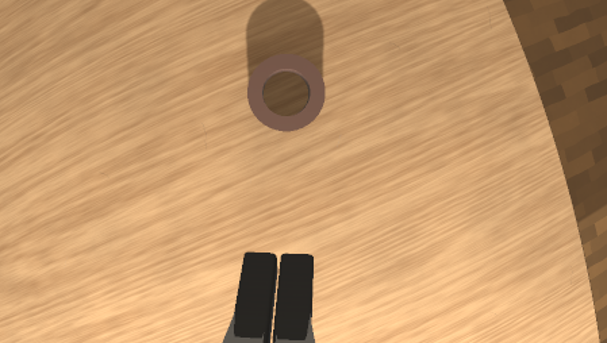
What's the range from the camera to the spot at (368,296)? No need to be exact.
34 cm

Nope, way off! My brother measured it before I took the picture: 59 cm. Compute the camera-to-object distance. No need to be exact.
59 cm

